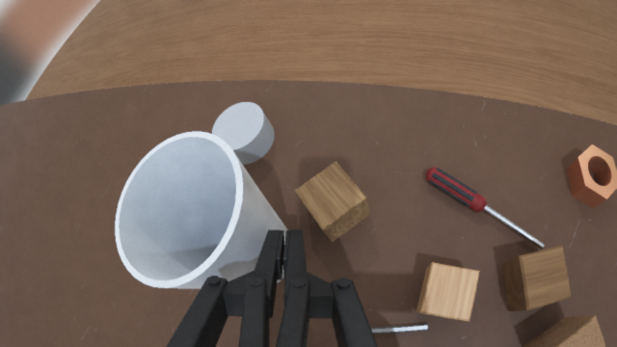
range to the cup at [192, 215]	18 cm.
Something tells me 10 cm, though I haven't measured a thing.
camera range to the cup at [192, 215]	18 cm.
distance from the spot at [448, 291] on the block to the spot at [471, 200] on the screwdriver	7 cm.
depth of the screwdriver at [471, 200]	18 cm.
